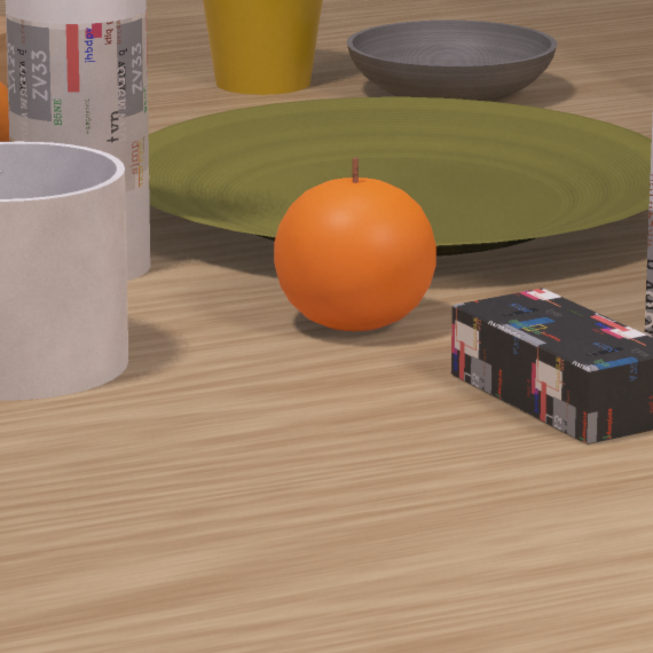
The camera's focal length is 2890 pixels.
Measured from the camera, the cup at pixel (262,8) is 1544 mm away.
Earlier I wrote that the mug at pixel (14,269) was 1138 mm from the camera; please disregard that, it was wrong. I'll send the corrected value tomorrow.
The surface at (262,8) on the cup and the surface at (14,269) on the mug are 490 mm apart.
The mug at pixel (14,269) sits 1085 mm from the camera.
